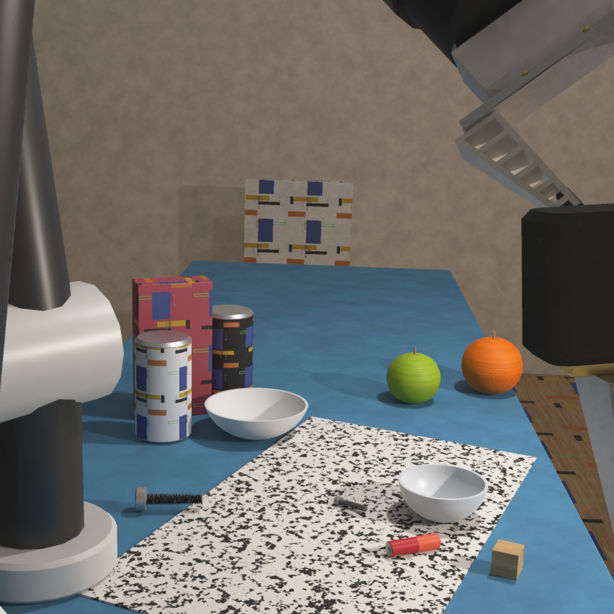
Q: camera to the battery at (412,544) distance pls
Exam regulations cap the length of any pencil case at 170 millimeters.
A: Its depth is about 890 millimeters.
